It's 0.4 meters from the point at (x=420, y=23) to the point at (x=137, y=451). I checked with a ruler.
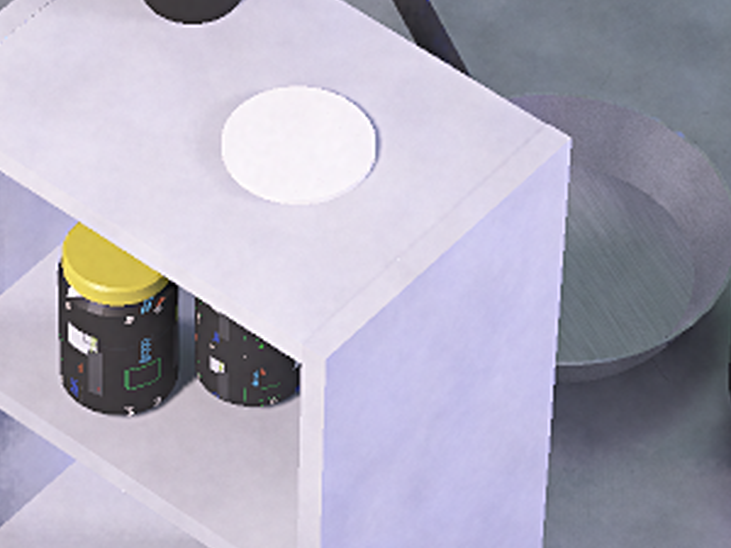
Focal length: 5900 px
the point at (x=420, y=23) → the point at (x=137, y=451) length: 0.4 meters
